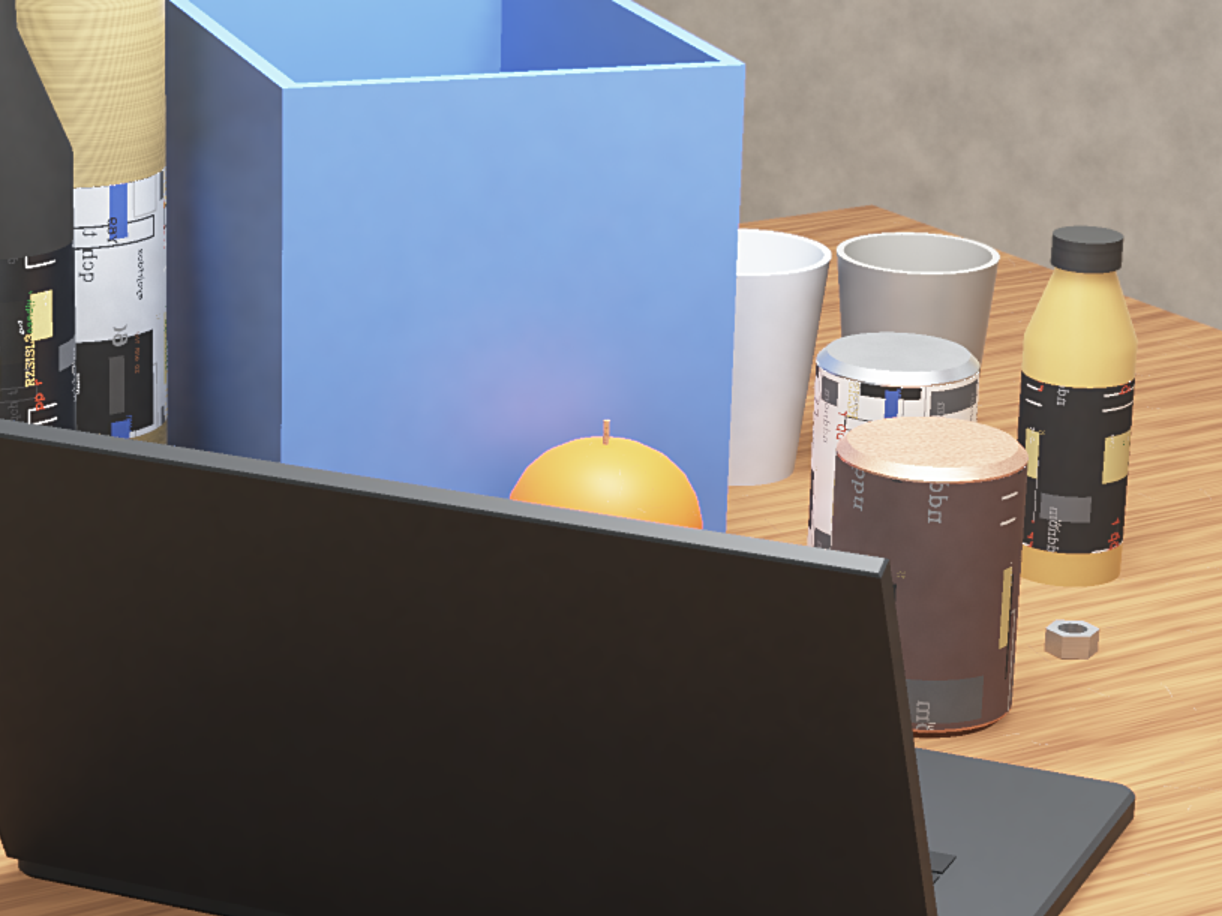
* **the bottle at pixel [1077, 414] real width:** 0.05 meters
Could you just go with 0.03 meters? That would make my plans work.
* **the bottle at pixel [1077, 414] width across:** 0.05 meters
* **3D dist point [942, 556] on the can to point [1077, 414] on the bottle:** 0.2 meters
